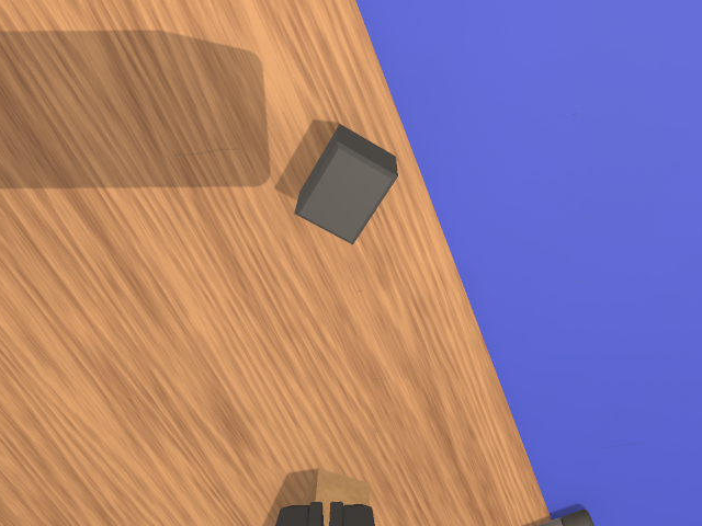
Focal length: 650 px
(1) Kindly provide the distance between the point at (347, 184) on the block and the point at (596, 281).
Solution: 10.4 centimetres.
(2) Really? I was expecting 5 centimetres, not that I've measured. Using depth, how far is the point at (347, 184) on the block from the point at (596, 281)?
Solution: 10.4 centimetres.
